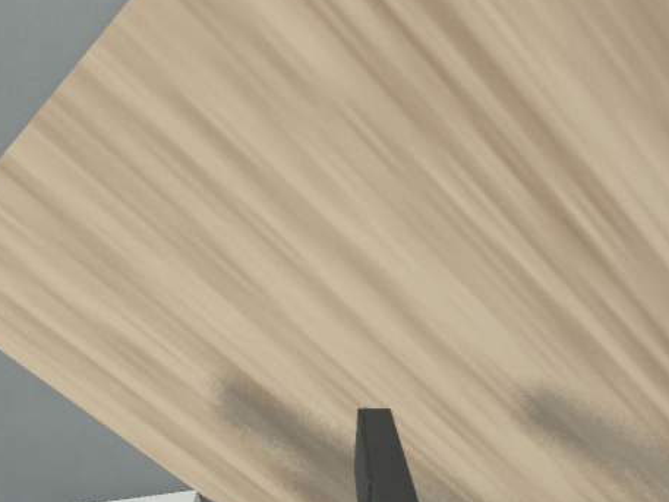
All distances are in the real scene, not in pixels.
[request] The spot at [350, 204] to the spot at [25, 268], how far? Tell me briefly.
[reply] Somewhere around 10.2 centimetres.
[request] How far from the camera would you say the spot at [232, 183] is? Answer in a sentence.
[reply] The spot at [232, 183] sits about 14.3 centimetres away.
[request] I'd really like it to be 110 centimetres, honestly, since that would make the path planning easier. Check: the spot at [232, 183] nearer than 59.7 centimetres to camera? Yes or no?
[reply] yes
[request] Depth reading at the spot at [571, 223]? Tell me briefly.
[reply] 15.3 centimetres from the camera.
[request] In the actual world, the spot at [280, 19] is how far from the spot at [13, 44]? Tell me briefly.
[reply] Around 7.2 centimetres, point to point.
